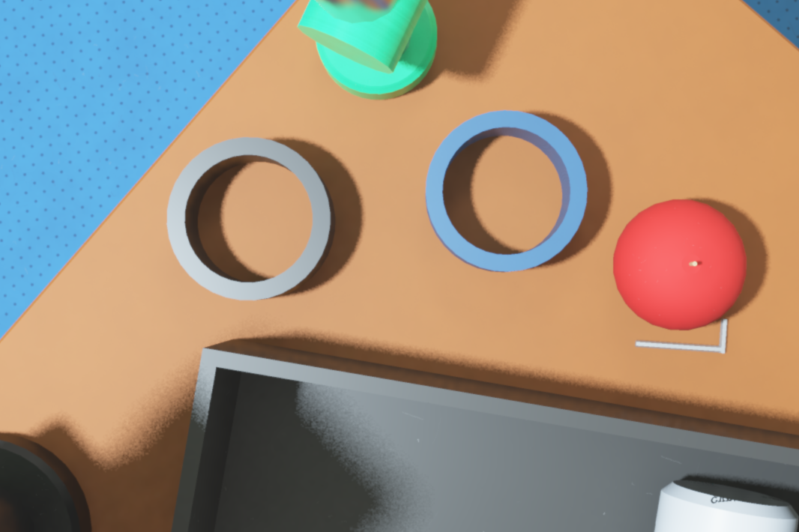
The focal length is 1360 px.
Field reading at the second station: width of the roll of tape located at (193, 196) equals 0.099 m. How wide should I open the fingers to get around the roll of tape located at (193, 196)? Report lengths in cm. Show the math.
True span = 9.9 cm (from the question)
Answer: 9.9 cm
